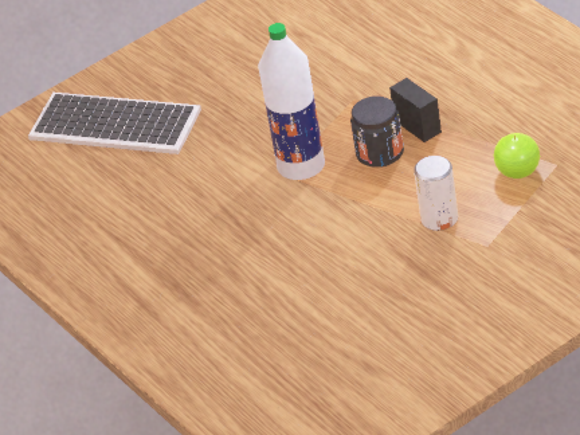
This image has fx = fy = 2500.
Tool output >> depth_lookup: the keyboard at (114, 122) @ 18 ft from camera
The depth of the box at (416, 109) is 17.3 ft.
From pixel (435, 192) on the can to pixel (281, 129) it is 1.2 ft.
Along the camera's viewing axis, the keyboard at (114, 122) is 18 ft out.
